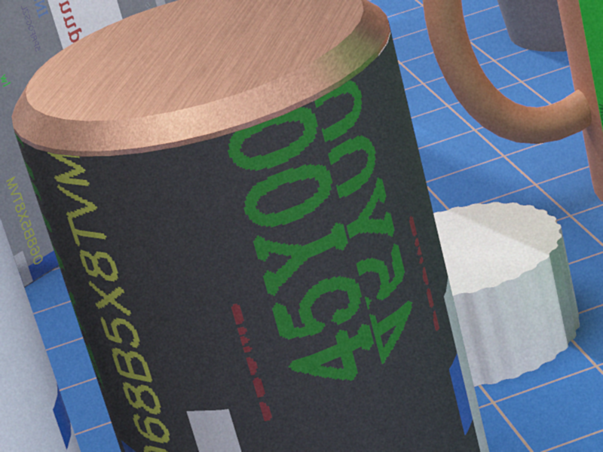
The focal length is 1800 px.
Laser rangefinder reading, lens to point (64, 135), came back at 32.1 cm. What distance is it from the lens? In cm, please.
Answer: 32.1
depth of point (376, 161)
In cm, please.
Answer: 32.8
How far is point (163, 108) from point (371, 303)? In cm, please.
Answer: 5.4
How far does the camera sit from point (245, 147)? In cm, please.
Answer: 31.2
